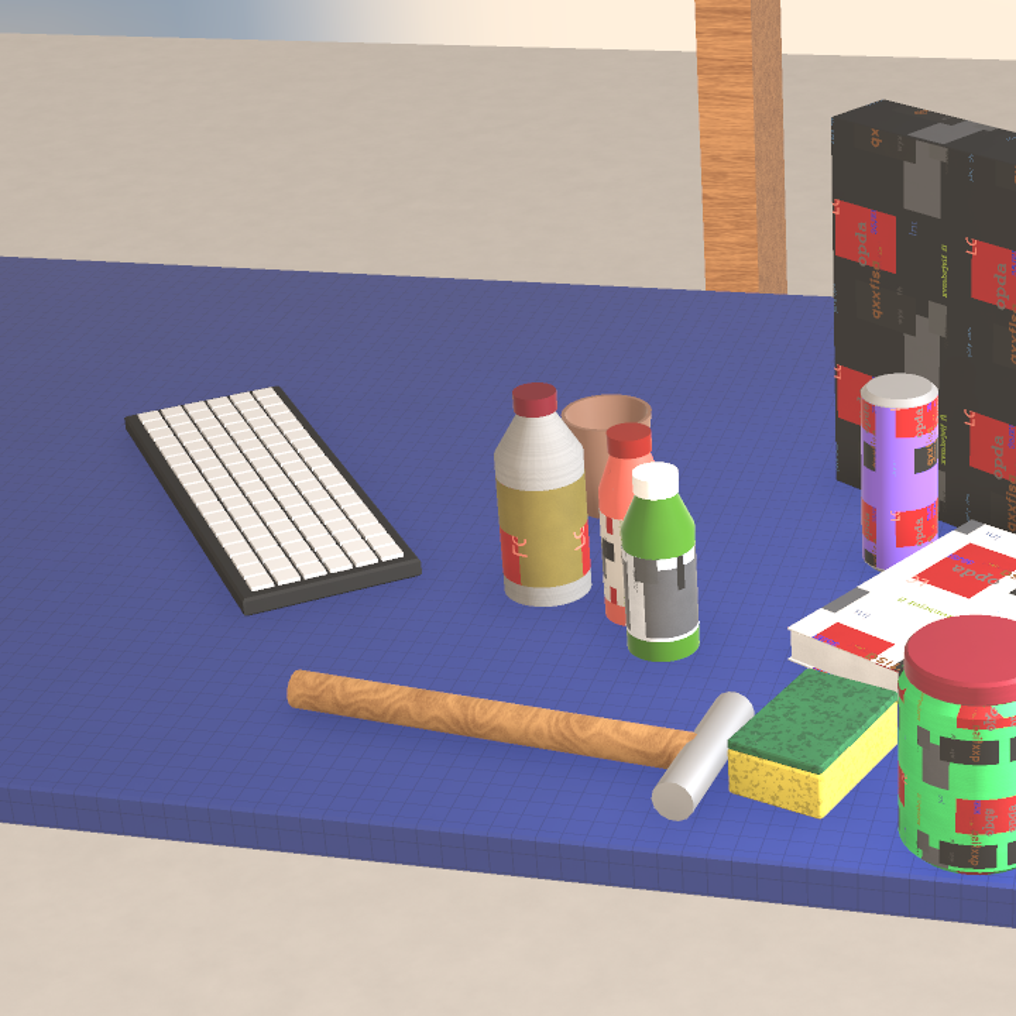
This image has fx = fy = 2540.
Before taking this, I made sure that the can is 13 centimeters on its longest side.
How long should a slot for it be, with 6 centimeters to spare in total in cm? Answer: 19 centimeters.
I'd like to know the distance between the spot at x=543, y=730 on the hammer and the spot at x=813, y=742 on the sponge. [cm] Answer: 17 centimeters.
